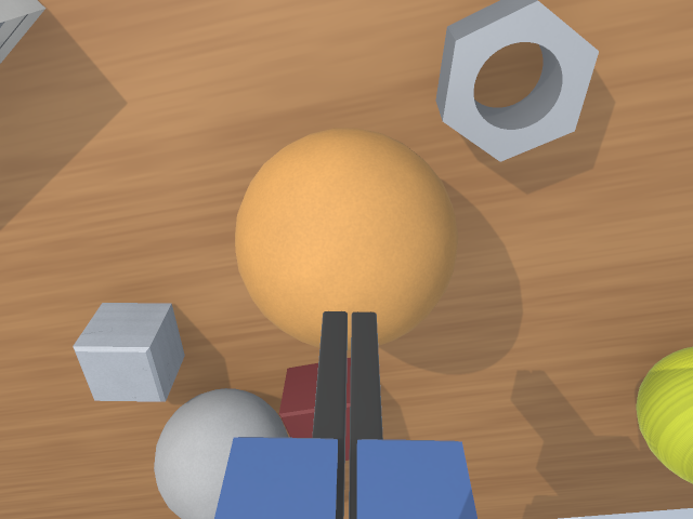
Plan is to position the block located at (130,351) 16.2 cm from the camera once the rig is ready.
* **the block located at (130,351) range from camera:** 20 cm.
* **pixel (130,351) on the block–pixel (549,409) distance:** 18.4 cm.
